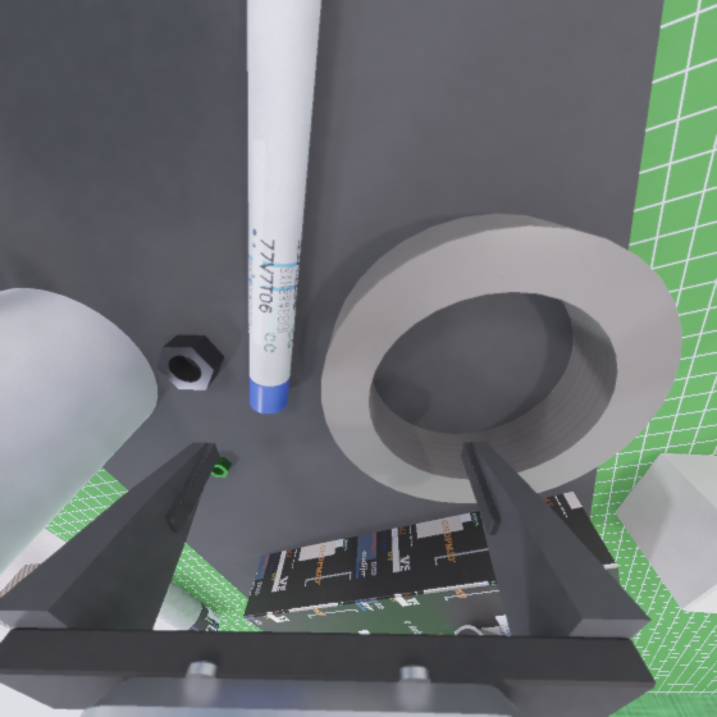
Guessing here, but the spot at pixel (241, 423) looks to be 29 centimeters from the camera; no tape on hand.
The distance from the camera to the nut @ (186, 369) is 12 centimeters.
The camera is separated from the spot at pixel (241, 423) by 14 centimeters.
